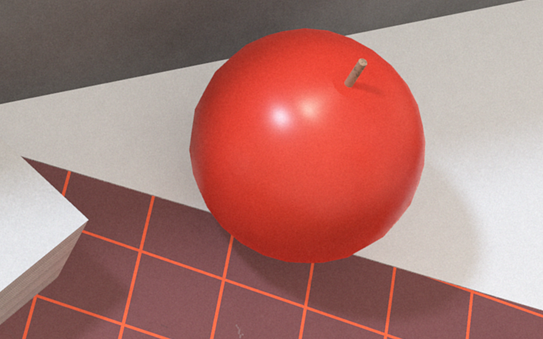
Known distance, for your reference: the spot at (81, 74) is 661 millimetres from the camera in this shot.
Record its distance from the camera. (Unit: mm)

661 millimetres

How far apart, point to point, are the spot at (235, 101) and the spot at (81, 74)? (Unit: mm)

69 millimetres

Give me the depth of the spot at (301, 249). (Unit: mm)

625 millimetres

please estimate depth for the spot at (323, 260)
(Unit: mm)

635 millimetres

